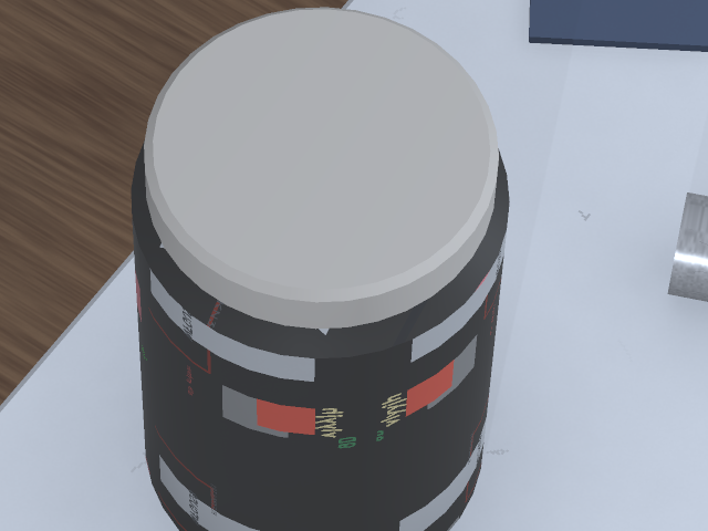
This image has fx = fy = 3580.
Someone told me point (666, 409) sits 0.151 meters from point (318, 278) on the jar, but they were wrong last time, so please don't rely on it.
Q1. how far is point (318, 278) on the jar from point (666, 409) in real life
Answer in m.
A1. About 0.171 meters.

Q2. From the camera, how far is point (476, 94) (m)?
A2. About 0.794 meters.

